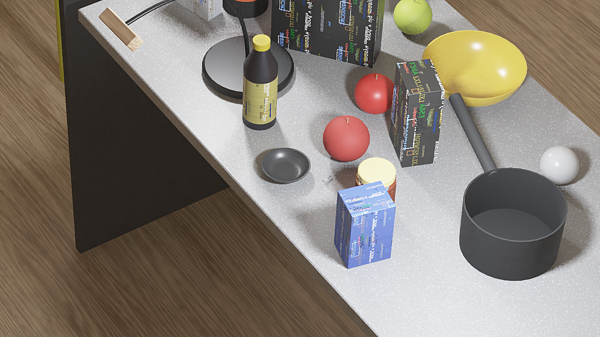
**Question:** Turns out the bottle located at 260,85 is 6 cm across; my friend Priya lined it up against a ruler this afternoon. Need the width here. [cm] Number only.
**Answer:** 6

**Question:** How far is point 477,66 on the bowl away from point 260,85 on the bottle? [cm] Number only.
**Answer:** 45

